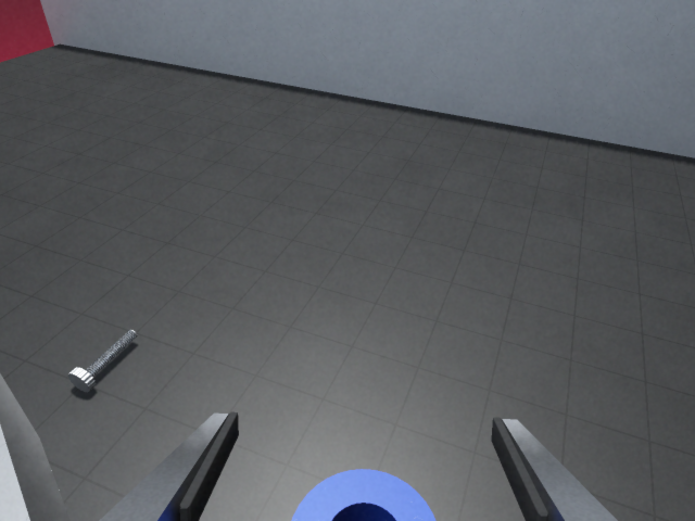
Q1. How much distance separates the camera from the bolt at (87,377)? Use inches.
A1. About 11 in.

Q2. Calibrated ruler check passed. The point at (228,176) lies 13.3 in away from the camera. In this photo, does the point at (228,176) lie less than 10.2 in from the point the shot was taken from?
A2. No.

